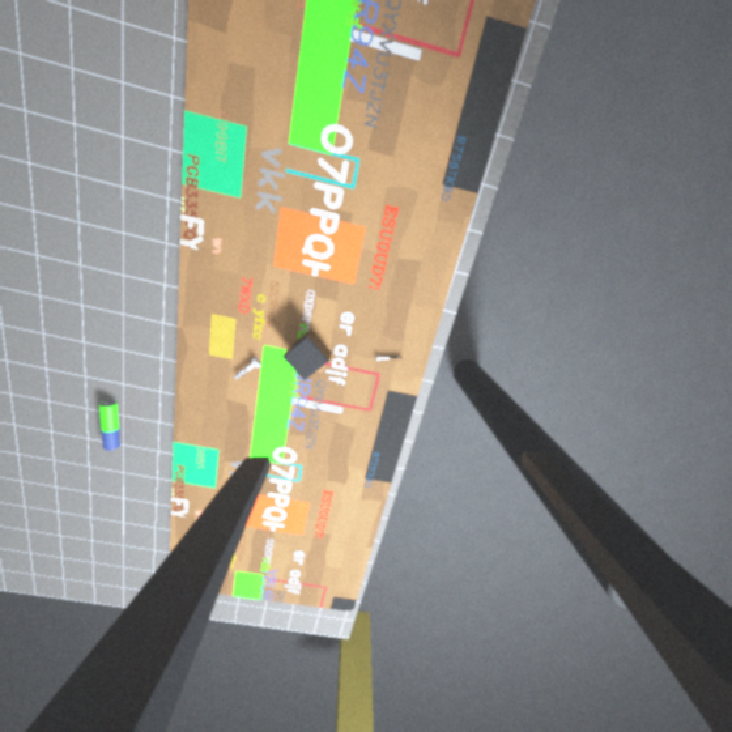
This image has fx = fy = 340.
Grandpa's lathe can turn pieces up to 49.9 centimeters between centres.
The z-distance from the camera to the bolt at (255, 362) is 31.5 centimeters.
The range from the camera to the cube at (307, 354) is 29.2 centimeters.
